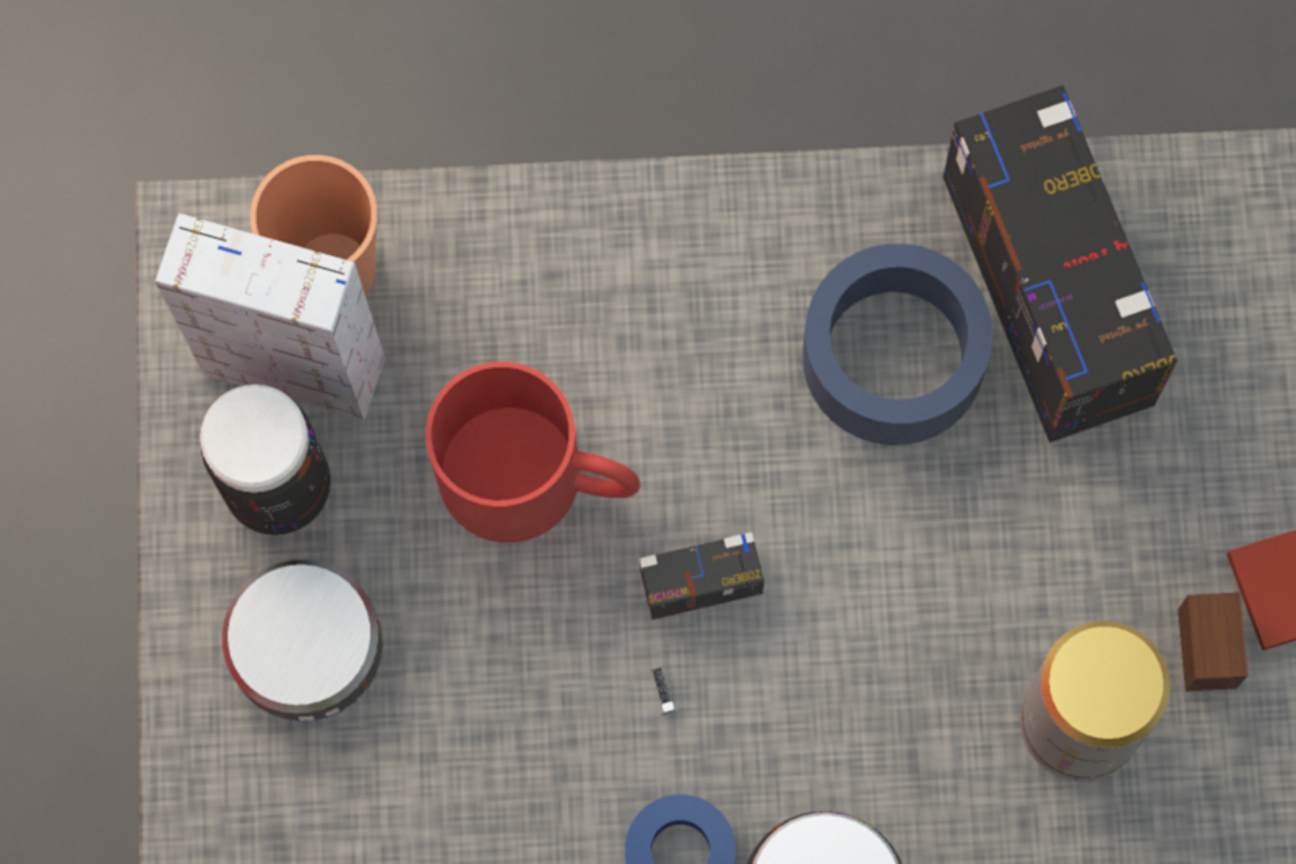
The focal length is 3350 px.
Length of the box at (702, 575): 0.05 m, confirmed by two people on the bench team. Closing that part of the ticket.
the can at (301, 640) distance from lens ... 1.42 m
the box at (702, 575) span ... 0.05 m
